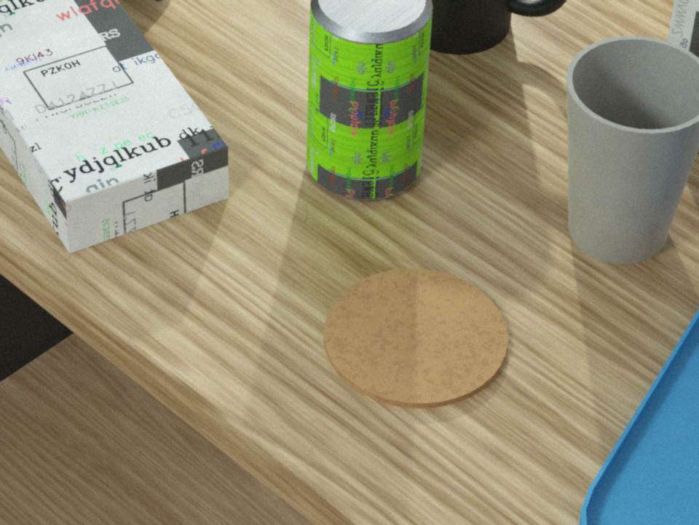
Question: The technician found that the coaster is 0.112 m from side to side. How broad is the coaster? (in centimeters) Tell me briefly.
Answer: The coaster has a width of 11.2 centimetres.

